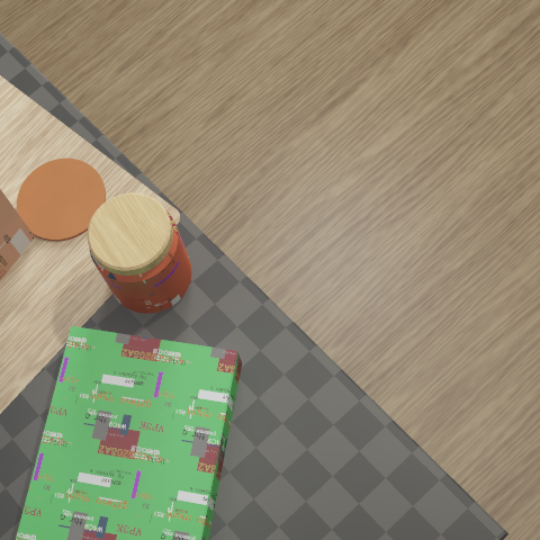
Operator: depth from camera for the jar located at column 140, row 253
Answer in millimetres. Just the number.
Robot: 772
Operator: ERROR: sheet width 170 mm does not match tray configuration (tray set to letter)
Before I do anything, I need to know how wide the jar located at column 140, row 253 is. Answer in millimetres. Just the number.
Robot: 71
